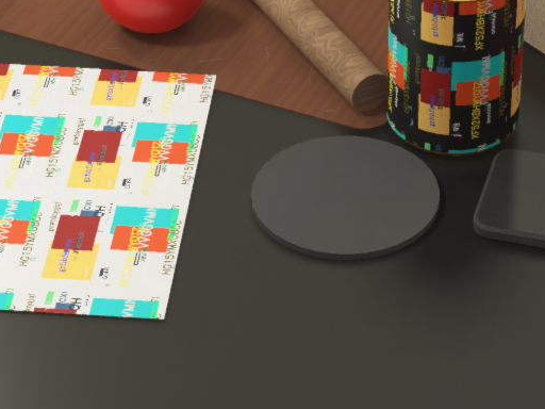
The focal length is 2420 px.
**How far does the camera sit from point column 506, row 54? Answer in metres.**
about 1.3 m

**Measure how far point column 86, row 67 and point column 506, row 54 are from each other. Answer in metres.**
about 0.26 m

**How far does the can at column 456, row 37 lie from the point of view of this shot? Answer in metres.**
about 1.28 m

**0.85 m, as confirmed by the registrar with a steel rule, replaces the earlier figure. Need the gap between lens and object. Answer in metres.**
0.85 m

